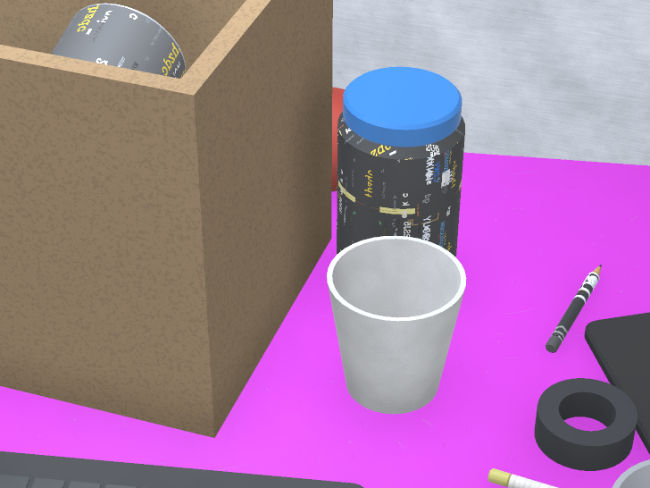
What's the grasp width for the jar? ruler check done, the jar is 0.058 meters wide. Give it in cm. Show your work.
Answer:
Physical span ≈ 5.8 cm (as stated)
Answer: 5.8 cm
